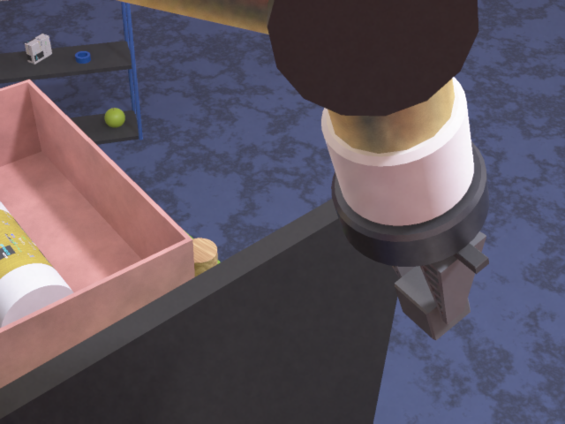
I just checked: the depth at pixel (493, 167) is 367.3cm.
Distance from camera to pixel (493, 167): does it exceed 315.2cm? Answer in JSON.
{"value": true}

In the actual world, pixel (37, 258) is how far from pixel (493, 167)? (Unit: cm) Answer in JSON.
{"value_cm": 284.6}

